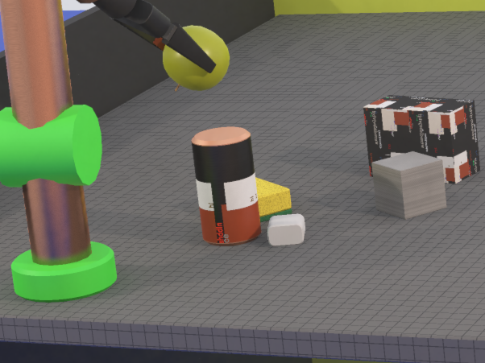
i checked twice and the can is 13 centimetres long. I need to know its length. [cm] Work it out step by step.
True span = 13.0 cm (as stated)
There's nothing to calculate: the length is 13.0 cm.
